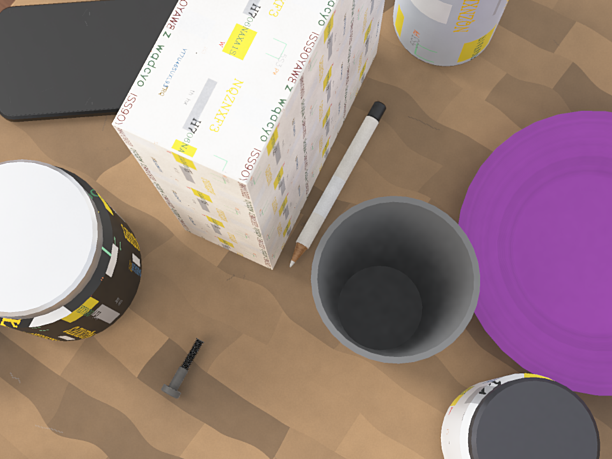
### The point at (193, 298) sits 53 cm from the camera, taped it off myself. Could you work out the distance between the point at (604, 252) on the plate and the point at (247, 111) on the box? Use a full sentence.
Between the point at (604, 252) on the plate and the point at (247, 111) on the box, the distance is 27.9 cm.

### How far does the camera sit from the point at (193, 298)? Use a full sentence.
Relative to the camera, the point at (193, 298) sits at a depth of 53 cm.

